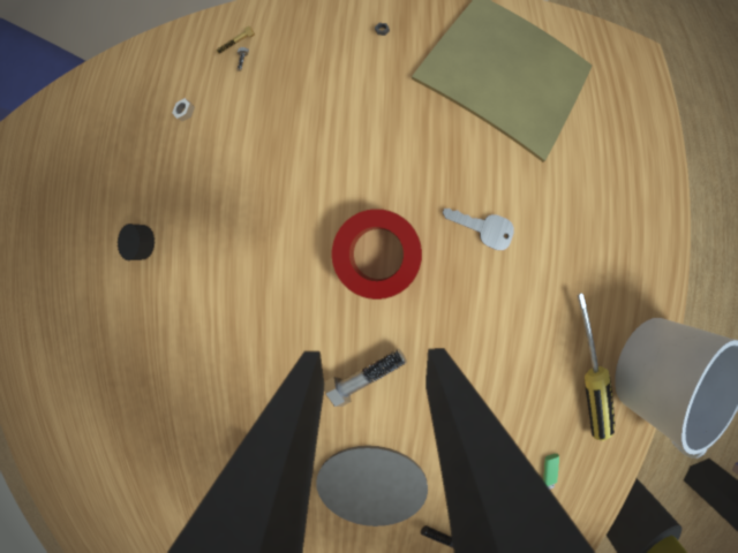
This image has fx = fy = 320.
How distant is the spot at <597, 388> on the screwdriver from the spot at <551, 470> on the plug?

around 8 centimetres

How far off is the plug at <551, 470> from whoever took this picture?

around 20 centimetres

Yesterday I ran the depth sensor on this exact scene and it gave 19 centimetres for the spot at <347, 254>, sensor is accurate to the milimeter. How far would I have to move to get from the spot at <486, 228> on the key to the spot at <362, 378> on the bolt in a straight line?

around 12 centimetres

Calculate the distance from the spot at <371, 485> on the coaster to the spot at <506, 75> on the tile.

around 32 centimetres

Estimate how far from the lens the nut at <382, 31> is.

around 19 centimetres

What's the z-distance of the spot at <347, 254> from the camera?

19 centimetres

